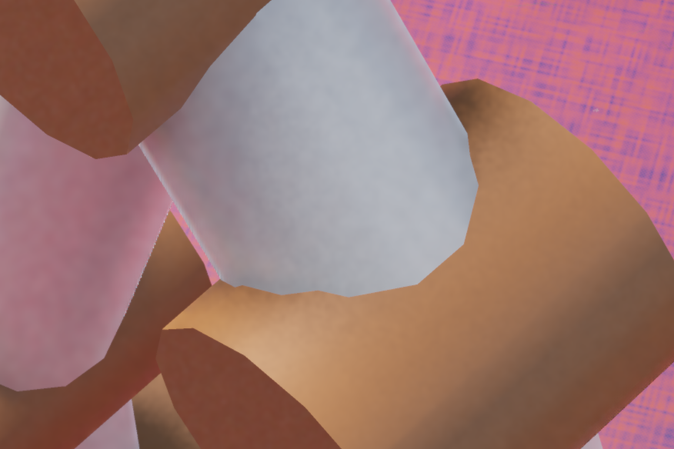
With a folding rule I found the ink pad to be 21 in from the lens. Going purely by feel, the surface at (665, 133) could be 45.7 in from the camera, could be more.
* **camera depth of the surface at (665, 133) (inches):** 68.9
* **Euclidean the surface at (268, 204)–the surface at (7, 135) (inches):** 5.3
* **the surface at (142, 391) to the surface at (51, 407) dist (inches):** 6.2
